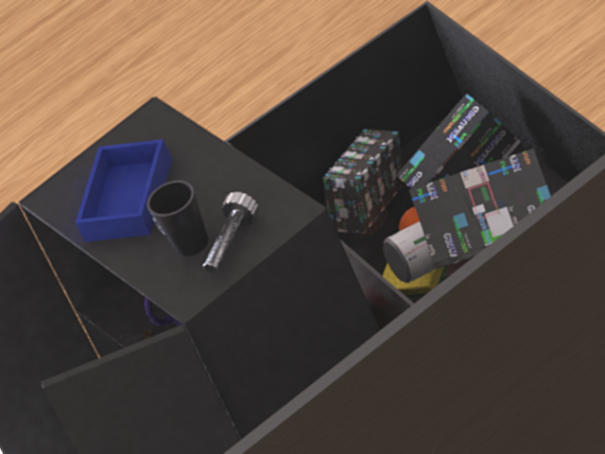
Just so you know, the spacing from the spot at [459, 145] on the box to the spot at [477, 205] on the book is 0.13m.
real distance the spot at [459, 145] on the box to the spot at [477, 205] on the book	0.13m
